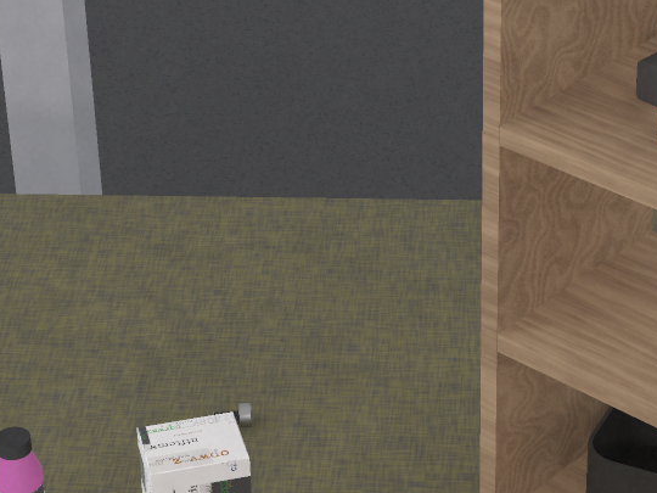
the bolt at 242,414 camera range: 2.1 metres
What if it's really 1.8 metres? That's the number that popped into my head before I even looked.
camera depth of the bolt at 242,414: 2.1 metres
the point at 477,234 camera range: 2.4 metres
